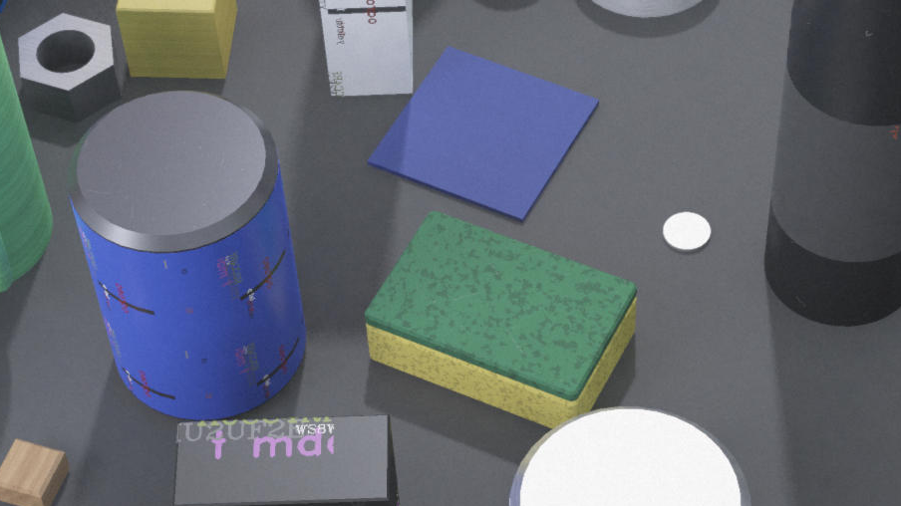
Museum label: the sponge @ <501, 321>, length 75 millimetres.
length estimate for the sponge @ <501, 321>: 75 millimetres
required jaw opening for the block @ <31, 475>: 18 millimetres
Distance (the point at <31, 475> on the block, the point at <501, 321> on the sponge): 149 millimetres
